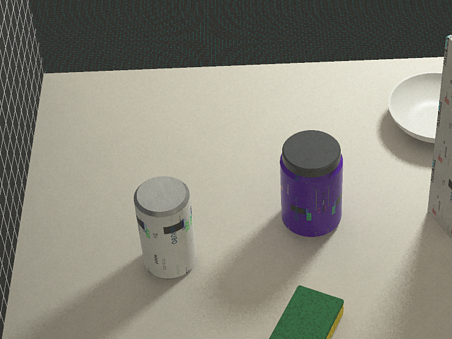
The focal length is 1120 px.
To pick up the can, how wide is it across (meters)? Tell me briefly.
About 0.06 metres across.
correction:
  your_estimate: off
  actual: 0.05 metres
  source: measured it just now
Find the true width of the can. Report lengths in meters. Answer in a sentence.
The stated value is 0.05 metres.
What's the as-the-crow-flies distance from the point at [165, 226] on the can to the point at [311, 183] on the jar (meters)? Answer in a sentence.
It comes to 0.14 metres.
